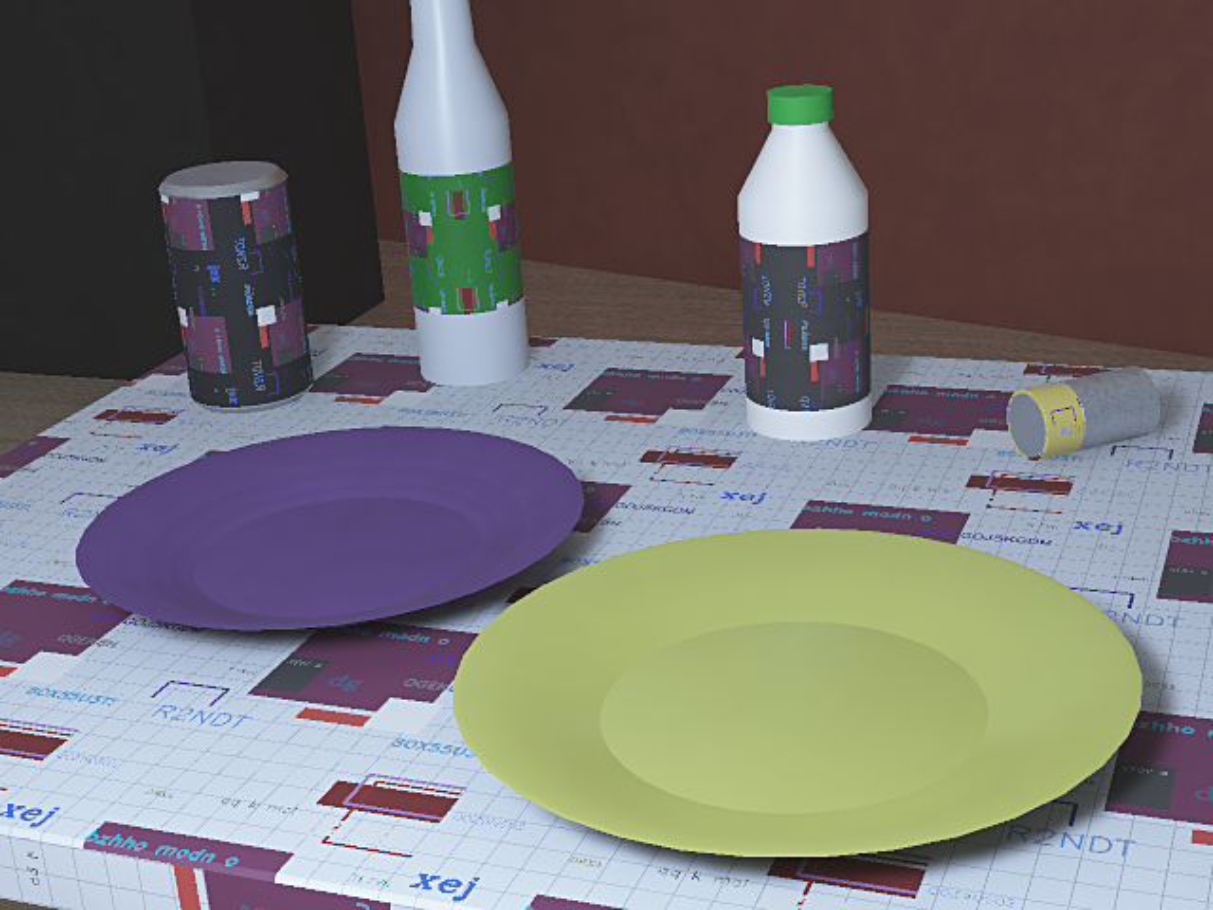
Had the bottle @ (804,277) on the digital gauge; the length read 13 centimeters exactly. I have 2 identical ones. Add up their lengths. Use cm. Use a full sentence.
That would be 26 cm.

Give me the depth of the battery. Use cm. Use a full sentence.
The distance from the camera to the battery is 65.8 cm.

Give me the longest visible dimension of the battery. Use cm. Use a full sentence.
The longest visible dimension of the battery is 5.4 cm.

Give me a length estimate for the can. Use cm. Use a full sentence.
The overall length of the can works out to 10.1 cm.

